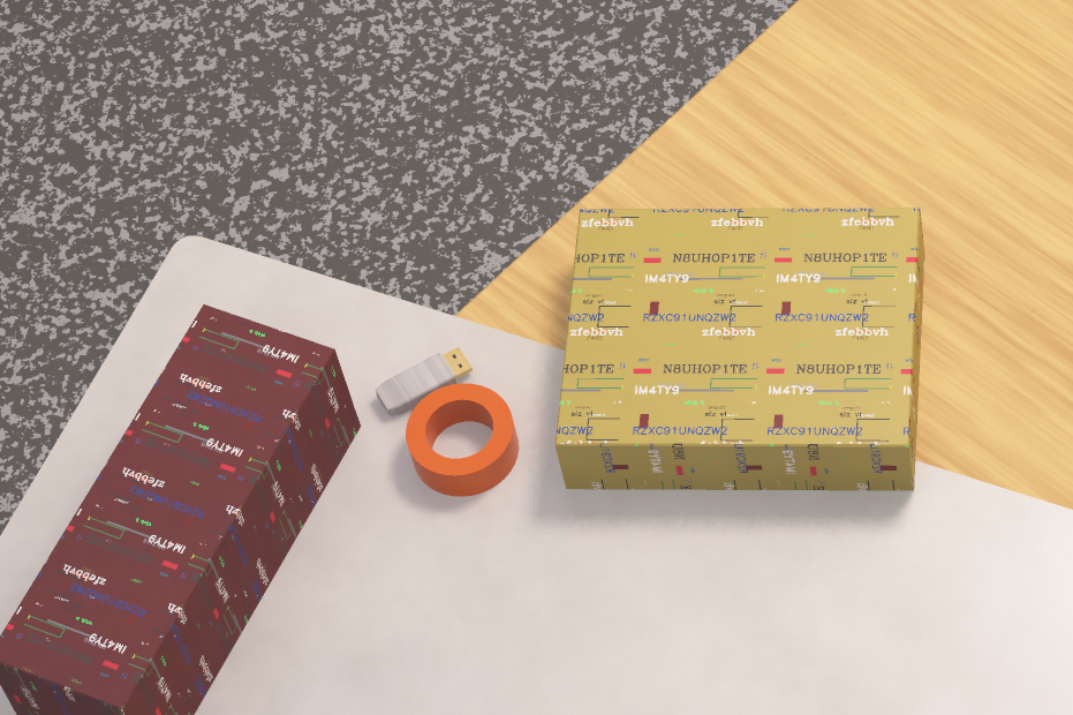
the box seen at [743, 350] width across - 16 cm
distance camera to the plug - 182 cm
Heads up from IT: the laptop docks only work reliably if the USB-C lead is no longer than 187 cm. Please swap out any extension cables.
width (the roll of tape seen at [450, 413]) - 5 cm
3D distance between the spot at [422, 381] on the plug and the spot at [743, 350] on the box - 16 cm
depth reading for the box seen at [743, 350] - 177 cm
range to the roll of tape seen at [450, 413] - 180 cm
